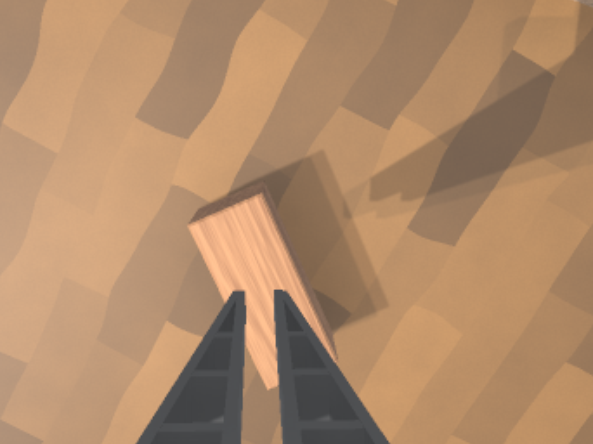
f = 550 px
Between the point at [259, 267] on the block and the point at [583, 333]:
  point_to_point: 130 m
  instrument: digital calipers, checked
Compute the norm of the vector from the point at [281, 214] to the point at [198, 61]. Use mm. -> 62 mm.
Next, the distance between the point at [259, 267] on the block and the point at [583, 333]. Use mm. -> About 130 mm, going by the photo. Is 130 m a typo?
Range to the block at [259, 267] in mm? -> 179 mm.
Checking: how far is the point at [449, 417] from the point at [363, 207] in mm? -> 93 mm.
